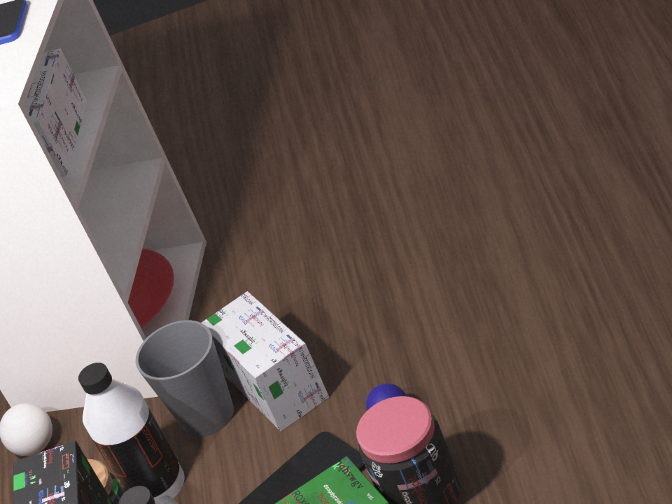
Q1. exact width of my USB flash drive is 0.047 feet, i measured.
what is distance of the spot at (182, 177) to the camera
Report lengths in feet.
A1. about 7 feet

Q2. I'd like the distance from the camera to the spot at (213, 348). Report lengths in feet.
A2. about 5.7 feet

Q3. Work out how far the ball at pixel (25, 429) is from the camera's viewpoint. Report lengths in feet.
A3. about 5.9 feet

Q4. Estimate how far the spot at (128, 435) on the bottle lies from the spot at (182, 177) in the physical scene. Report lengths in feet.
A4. about 1.8 feet

